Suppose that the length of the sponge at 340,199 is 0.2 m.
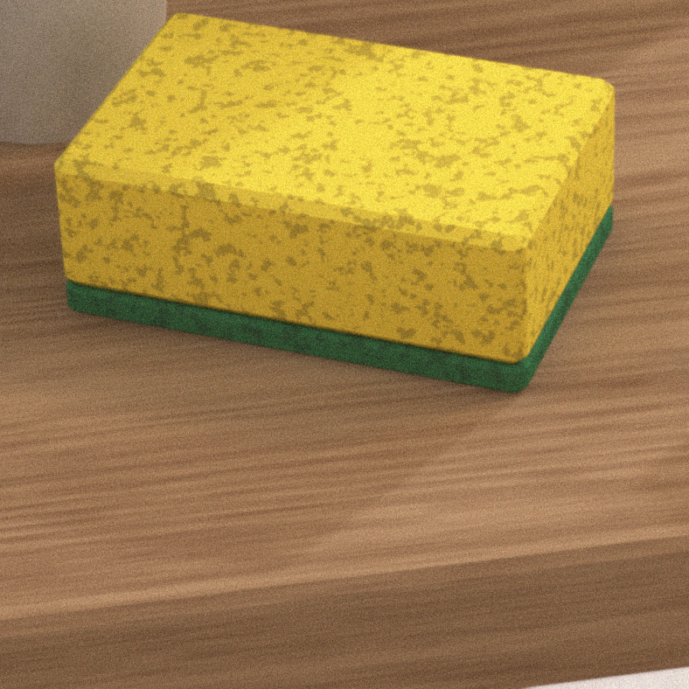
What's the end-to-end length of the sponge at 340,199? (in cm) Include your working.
True size ~ 20.0 cm (from the question)
No estimate is needed, so the answer is 20.0 cm.
